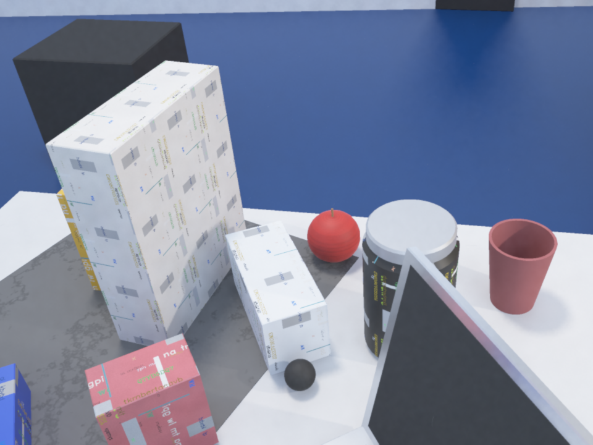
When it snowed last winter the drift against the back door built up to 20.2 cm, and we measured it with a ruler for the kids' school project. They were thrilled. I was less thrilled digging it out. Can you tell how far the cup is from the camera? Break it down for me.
True size ~ 9.7 cm
Edge pixels: (523, 219), (523, 313)
Size in the image = 313 - 219 = 94 px
Focal length ~ 600 px
Distance = focal length * true size / size in the image = 600 * 9.7 / 94 = 61.9 cm
